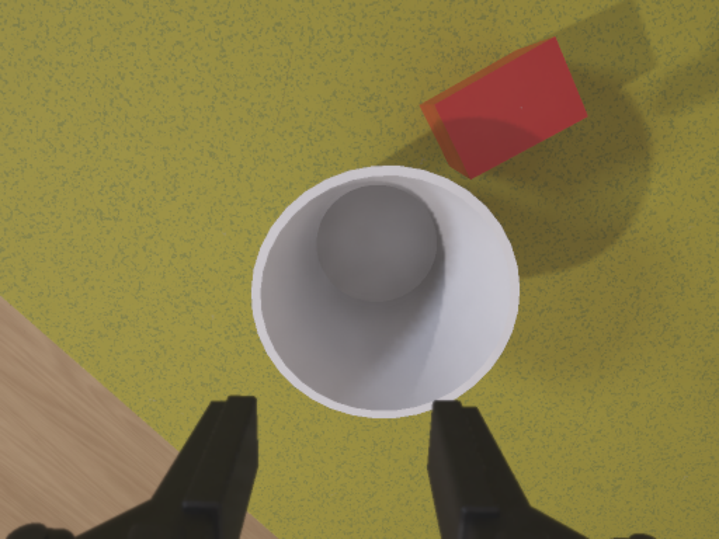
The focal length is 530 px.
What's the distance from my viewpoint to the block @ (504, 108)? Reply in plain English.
The depth of the block @ (504, 108) is 19 cm.
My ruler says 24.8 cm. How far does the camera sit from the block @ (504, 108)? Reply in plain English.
Along the camera's viewing axis, the block @ (504, 108) is 24.8 cm out.
